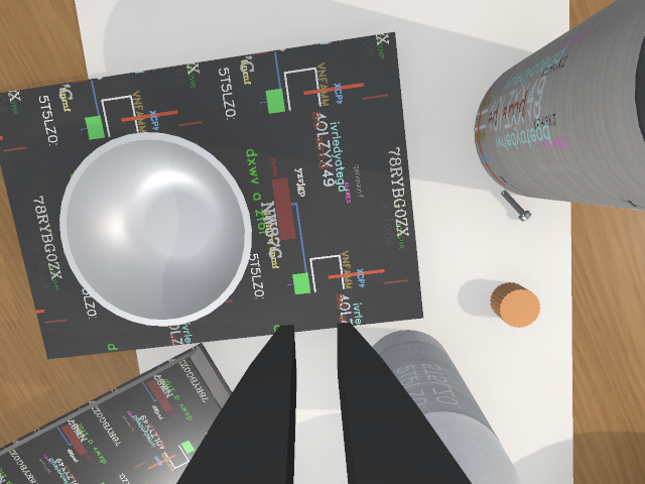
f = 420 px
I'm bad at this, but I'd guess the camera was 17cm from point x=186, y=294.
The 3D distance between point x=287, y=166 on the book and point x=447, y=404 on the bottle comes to 12cm.
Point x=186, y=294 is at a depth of 20cm.
